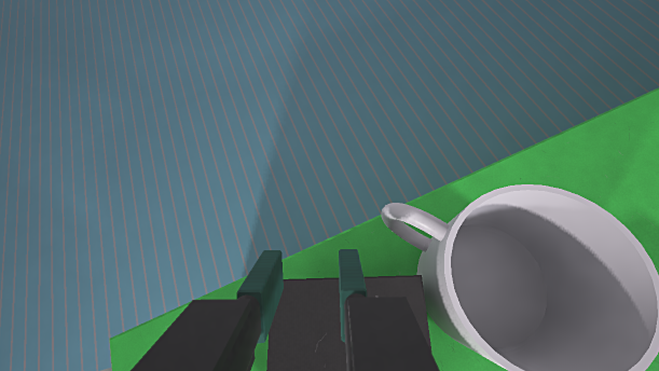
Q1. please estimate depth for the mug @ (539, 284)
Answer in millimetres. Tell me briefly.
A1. Maybe 184 millimetres.

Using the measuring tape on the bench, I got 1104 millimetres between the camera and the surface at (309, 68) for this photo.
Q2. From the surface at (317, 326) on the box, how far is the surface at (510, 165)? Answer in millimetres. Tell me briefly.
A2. 185 millimetres

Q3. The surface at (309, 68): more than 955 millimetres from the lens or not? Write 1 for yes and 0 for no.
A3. 1

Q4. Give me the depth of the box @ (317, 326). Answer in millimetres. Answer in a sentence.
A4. It's 127 millimetres away.

